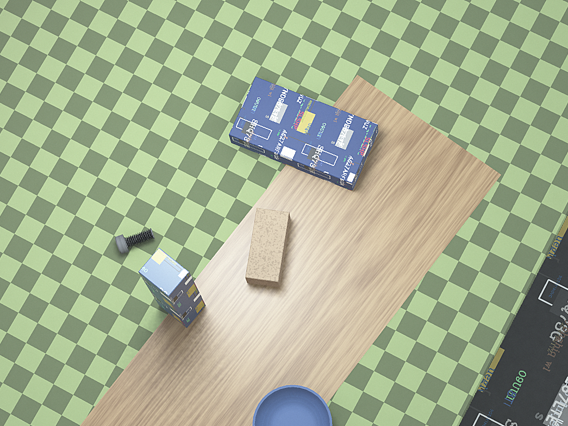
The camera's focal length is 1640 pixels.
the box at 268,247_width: 0.05m.
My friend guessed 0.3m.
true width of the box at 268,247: 0.05m.
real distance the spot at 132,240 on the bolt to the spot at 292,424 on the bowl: 0.33m.
